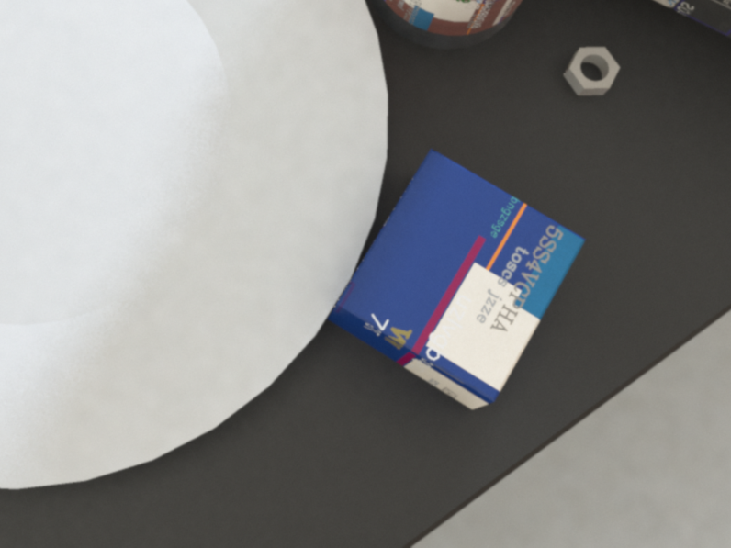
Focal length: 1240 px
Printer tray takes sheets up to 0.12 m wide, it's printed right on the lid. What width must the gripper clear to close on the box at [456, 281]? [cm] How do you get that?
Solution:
Depth ≈ 41.0 cm
Opposite edges: (378, 234), (534, 328)
Apparent size = √((534 − 378)² + (328 − 234)²) = 182 px
True size = depth × apparent size / focal length = 41.0 × 182 / 1240 = 6.0 cm
